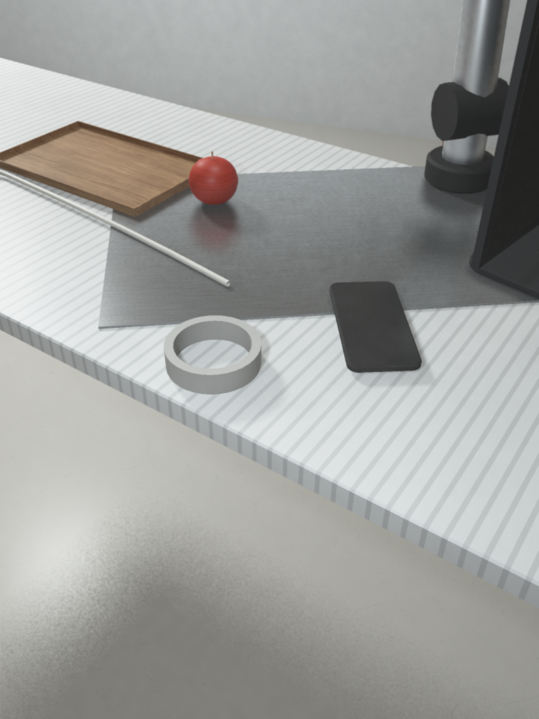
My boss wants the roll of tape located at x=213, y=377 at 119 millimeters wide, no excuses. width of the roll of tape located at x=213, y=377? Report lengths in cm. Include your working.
Depth: about 67.4 cm
Edge pixels: (164, 354), (260, 354)
Apparent size = 260 - 164 = 96 px
Focal length: about 710 px
Real size = depth * apparent size / focal length = 67.4 * 96 / 710 = 9.1 cm
